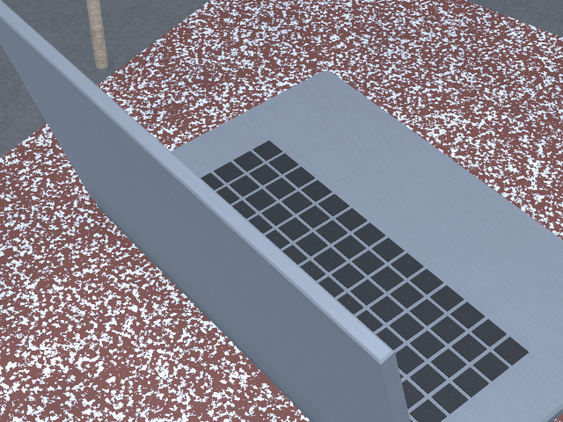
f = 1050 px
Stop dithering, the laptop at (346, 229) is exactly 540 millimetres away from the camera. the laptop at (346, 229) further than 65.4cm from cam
No
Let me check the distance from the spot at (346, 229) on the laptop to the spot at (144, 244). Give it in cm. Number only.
10.3
